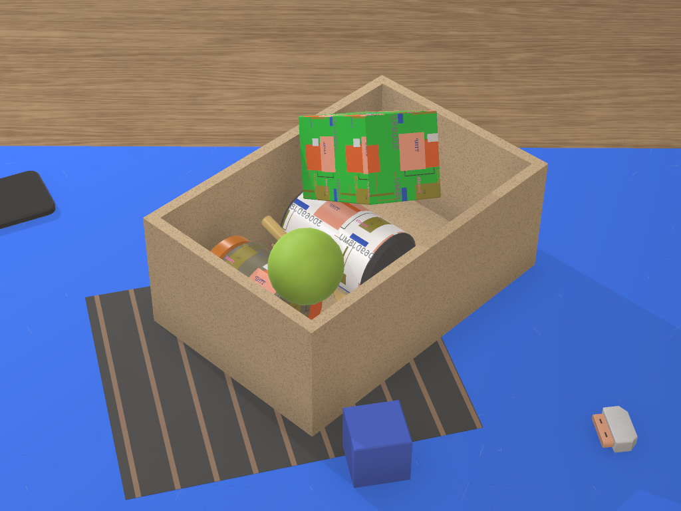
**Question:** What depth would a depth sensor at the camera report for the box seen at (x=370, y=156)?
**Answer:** The camera is 46.5 inches from the box seen at (x=370, y=156).

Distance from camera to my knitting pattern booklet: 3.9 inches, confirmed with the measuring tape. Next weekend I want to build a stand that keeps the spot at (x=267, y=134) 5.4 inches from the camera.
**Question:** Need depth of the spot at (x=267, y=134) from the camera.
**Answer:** The spot at (x=267, y=134) sits about 98.9 inches away.

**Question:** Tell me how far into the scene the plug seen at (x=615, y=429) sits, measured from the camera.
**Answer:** Roughly 45.9 inches.

